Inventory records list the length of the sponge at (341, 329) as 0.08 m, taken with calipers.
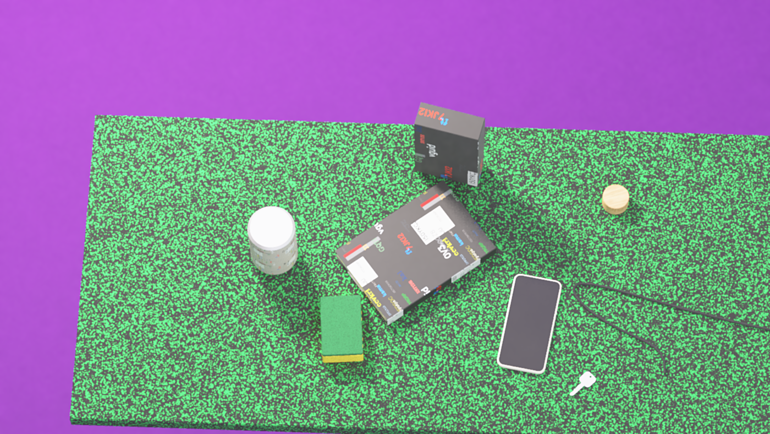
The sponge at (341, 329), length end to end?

0.08 m

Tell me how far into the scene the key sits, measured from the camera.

roughly 3.71 m

